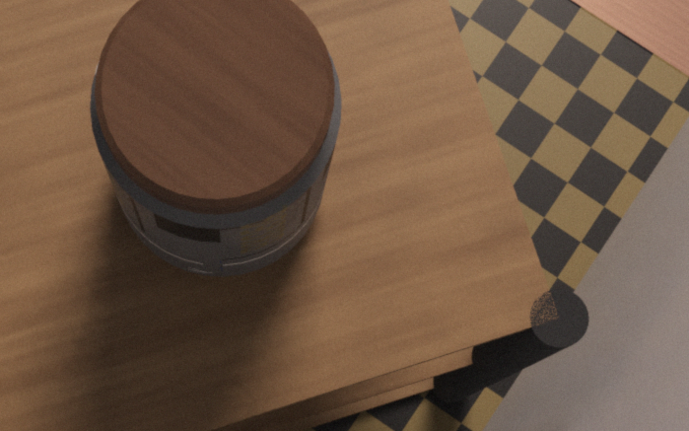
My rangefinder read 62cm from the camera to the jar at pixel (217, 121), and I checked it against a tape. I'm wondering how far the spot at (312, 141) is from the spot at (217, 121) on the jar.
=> about 3.5cm
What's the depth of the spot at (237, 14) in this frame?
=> about 62.7cm
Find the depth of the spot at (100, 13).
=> about 79.9cm
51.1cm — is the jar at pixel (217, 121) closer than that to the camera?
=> no
